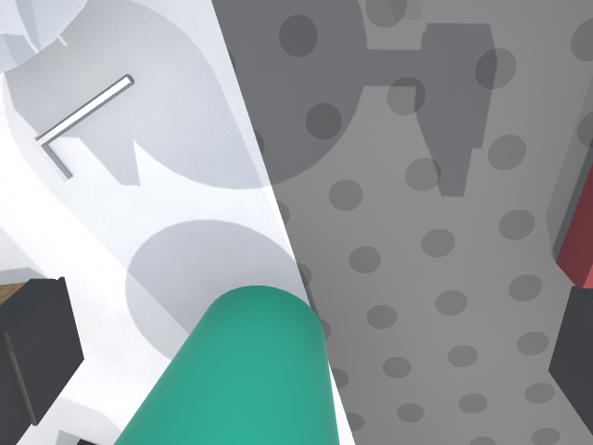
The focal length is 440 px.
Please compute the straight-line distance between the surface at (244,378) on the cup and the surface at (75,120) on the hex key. 4.1 inches
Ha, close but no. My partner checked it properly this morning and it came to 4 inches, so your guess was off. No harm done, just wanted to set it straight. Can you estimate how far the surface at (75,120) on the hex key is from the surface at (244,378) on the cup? 4 inches
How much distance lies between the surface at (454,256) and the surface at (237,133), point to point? 3.5 inches
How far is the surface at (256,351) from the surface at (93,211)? 3.3 inches
